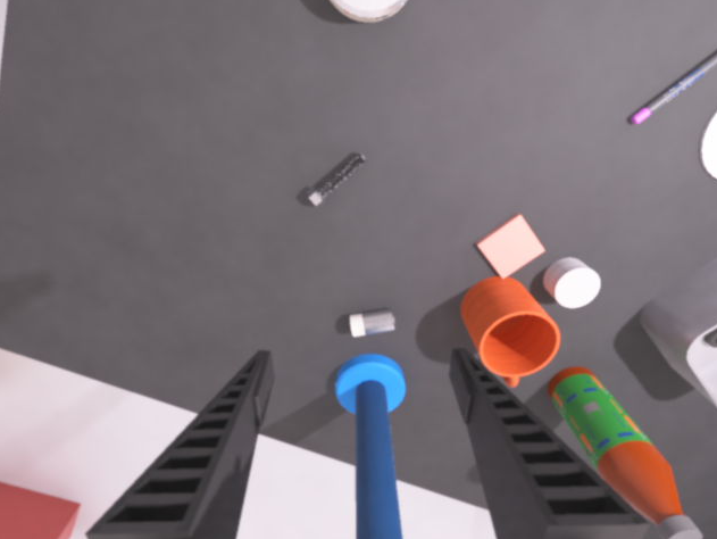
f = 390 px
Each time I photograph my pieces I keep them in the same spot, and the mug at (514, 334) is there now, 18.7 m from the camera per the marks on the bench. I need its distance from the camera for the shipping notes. About 18.7 inches, going by the photo. Is 18.7 m a typo?
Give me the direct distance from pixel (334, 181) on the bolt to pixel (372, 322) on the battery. 6.6 inches
